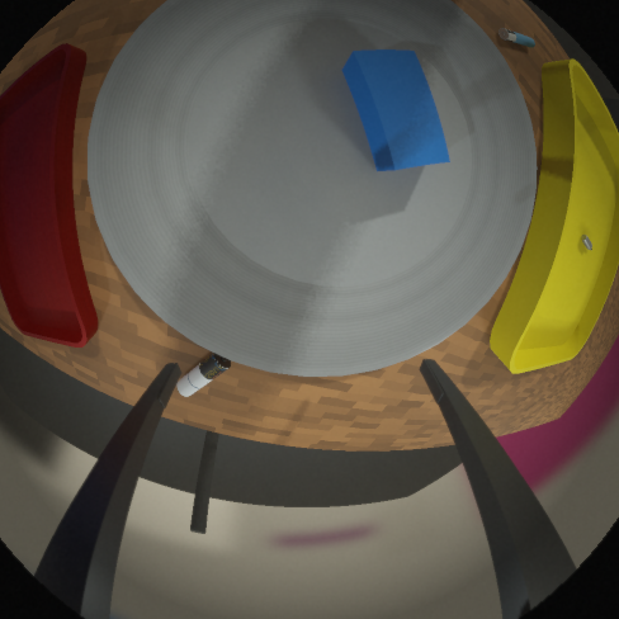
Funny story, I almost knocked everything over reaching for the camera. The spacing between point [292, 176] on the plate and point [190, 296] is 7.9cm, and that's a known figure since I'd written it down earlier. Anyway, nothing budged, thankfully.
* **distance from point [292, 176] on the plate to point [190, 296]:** 7.9cm.
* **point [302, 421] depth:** 19.9cm.
